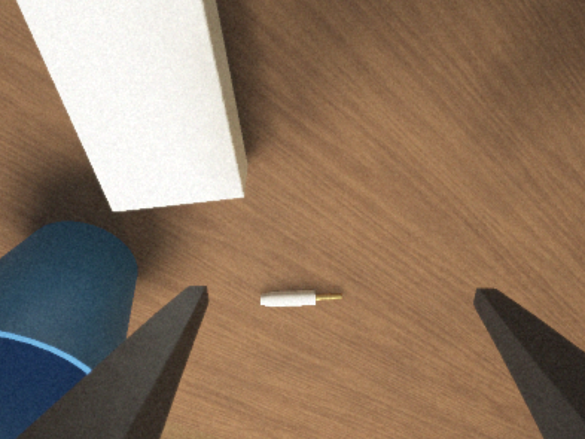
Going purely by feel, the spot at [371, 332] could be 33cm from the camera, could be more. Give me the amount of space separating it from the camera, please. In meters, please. Roughly 0.279 m.
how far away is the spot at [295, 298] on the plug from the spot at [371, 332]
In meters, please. ~0.072 m
